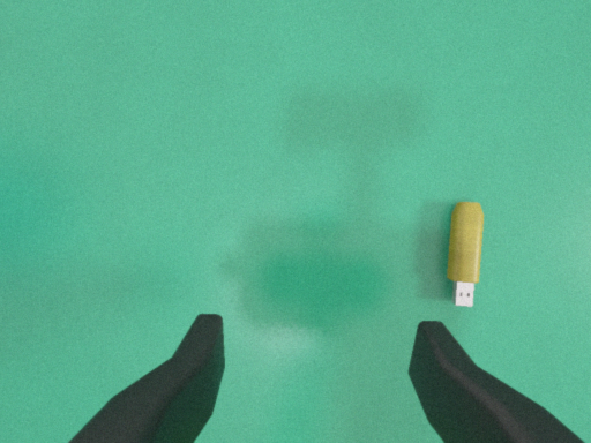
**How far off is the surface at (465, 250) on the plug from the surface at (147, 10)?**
210 mm

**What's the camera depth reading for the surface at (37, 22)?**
185 mm

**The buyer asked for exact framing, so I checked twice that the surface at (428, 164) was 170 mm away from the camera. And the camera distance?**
170 mm

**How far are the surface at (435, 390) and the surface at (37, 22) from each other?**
256 mm

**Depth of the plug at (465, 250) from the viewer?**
158 mm

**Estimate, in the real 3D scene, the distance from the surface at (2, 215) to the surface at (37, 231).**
22 mm

